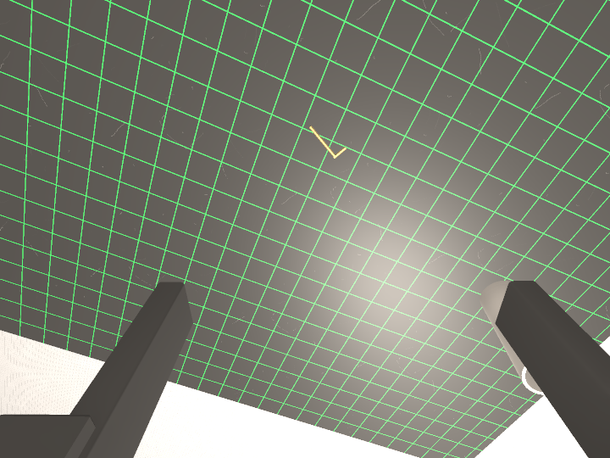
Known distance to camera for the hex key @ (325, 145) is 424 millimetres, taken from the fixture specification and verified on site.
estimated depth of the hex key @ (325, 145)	424 millimetres
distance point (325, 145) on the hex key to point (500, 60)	223 millimetres
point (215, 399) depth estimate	1900 millimetres
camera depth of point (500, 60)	379 millimetres
